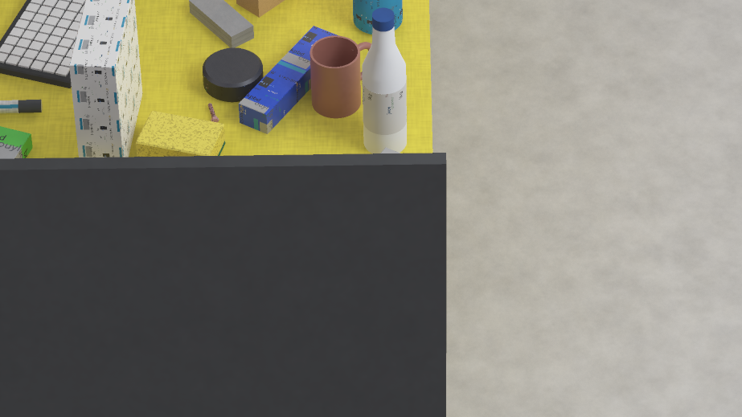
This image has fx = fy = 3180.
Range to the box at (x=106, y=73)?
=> 4.23 m
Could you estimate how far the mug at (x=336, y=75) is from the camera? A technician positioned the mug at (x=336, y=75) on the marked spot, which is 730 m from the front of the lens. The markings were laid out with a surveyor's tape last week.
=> 730 m can't be right. It looks like about 4.39 m.
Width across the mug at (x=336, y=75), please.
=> 0.07 m
